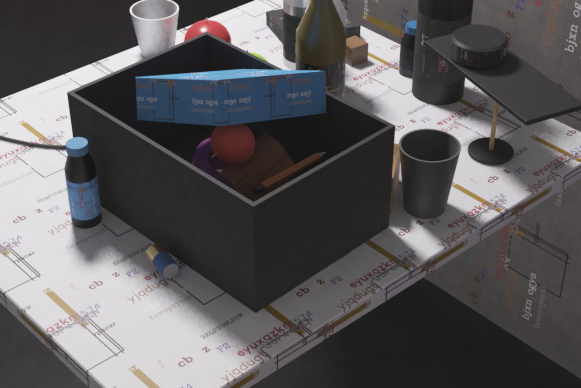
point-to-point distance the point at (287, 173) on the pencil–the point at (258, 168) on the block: 4cm
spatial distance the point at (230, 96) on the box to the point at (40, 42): 206cm
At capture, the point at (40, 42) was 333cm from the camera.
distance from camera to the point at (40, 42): 333cm
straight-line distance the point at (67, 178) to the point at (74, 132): 8cm
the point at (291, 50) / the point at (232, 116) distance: 54cm
